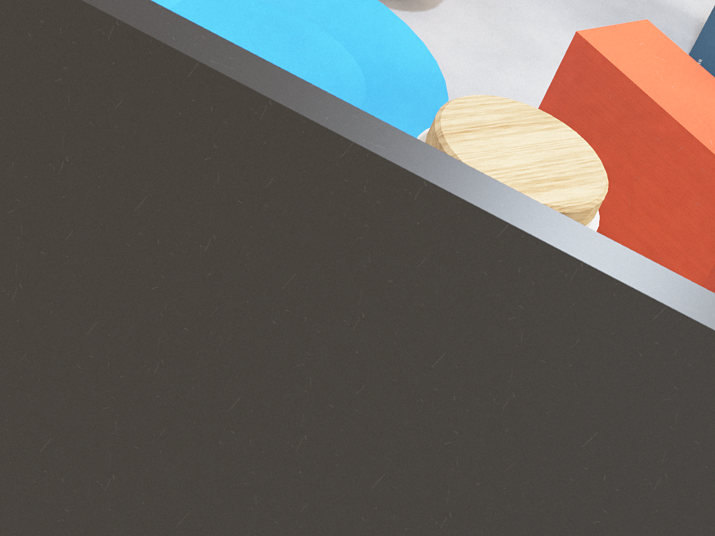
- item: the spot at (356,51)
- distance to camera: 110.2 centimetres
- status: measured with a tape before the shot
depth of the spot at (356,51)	110.2 centimetres
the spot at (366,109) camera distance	106.7 centimetres
